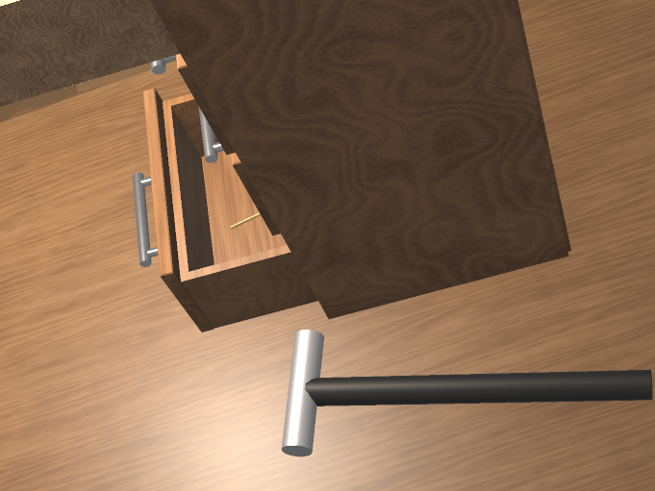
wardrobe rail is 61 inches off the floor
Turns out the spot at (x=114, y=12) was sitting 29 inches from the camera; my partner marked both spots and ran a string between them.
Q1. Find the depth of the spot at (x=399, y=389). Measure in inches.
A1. 37.5 inches

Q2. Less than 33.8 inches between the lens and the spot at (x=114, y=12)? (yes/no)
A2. yes

